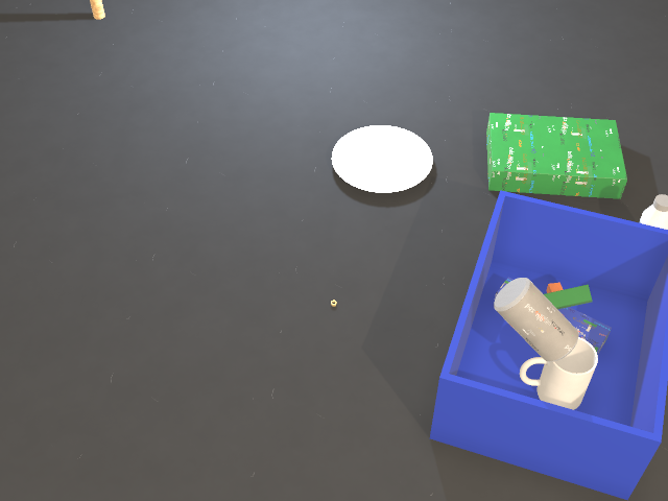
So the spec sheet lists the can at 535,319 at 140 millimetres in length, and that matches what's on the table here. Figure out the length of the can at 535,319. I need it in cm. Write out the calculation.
Actual span = 14.0 cm (given)
No estimate is needed, so the answer is 14.0 cm.
